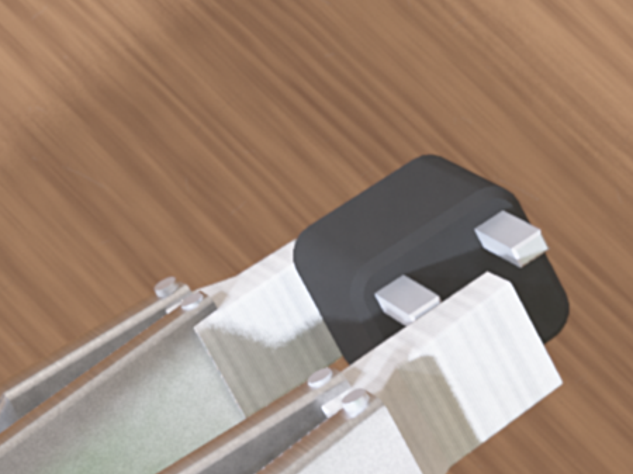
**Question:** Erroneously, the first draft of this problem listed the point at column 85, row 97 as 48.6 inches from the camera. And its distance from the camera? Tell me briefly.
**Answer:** Close to 66.3 inches.

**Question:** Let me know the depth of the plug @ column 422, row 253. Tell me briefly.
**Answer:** Roughly 23.4 inches from the viewpoint.

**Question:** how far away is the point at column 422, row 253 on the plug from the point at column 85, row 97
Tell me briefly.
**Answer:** ~43.4 inches

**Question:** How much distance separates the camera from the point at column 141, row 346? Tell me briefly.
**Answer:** That's 24.3 inches.

